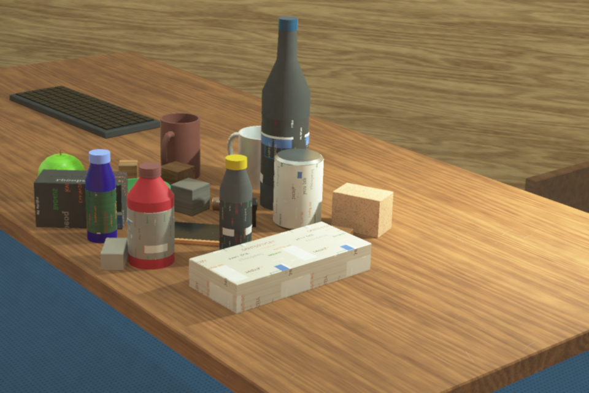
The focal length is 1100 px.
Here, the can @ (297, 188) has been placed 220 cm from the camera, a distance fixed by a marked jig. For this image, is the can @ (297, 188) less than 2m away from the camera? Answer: nope
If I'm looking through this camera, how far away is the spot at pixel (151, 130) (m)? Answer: 2.89m
